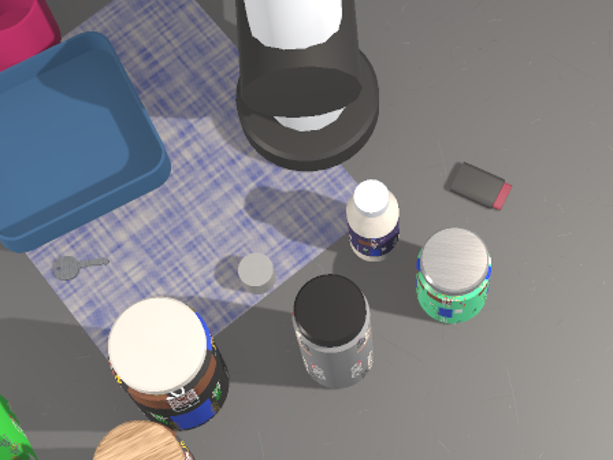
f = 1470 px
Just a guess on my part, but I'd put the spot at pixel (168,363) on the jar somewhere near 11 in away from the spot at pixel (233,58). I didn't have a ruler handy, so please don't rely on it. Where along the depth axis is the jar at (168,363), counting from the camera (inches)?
46.6 in
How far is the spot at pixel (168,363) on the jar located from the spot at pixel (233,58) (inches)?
14.7 in
